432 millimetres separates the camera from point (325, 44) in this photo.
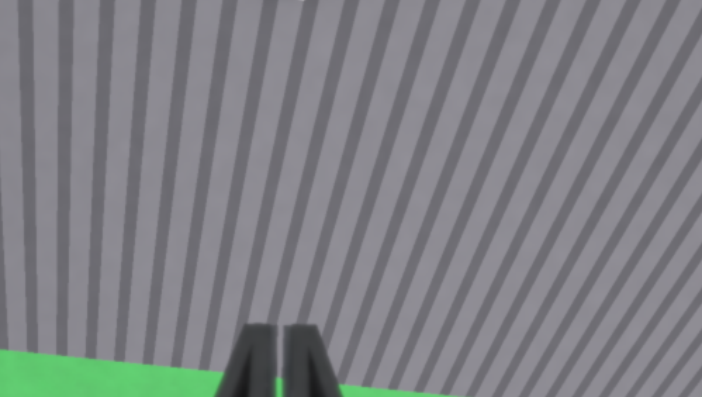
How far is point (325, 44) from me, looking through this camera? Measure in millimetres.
It's 432 millimetres away.
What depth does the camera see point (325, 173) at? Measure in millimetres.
Depth: 486 millimetres.
